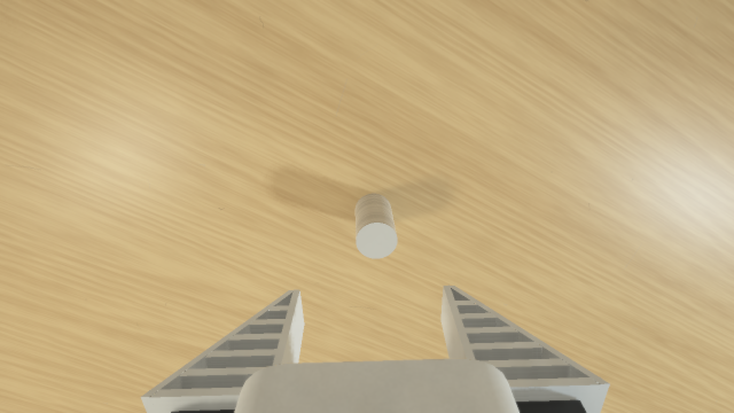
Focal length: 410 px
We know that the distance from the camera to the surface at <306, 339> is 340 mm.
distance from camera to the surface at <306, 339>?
340 mm
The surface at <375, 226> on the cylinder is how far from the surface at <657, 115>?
approximately 200 mm
